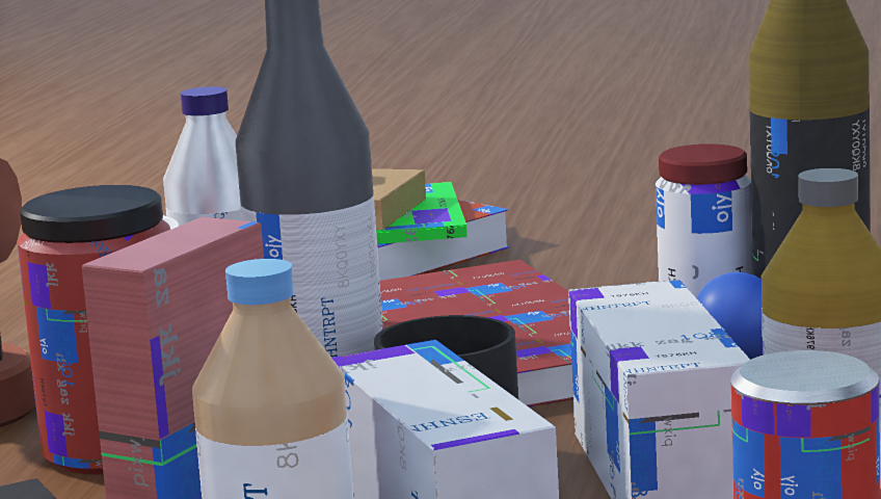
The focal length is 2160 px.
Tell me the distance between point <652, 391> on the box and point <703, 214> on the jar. 33.2 cm.
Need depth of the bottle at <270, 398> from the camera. 95.8 cm.
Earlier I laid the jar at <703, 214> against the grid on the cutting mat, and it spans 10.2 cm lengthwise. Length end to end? 10.2 cm.
